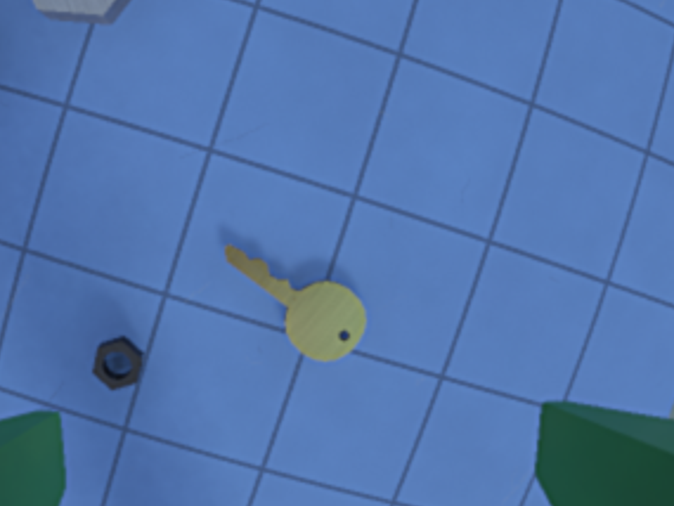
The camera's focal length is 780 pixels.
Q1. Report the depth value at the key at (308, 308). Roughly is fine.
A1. about 11 inches

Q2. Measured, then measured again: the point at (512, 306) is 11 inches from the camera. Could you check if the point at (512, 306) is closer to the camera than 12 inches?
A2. yes

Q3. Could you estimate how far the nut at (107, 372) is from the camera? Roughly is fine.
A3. about 10 inches

